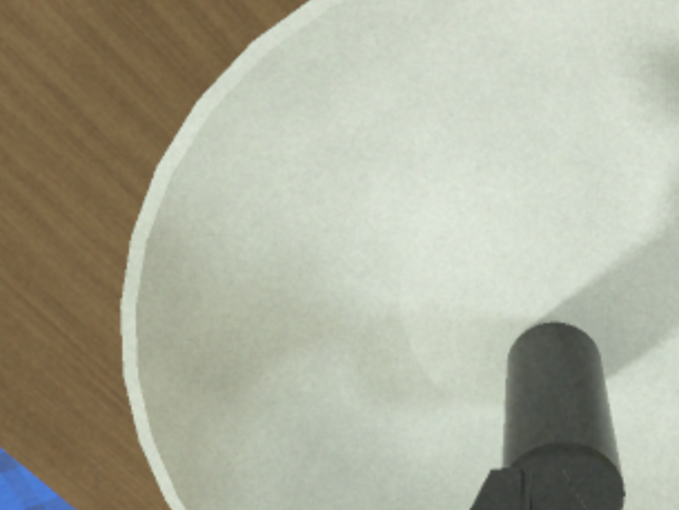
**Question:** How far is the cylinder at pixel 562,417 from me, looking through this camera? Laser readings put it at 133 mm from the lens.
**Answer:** 133 mm.

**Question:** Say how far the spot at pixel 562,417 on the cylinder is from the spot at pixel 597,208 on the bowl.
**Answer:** 46 mm.

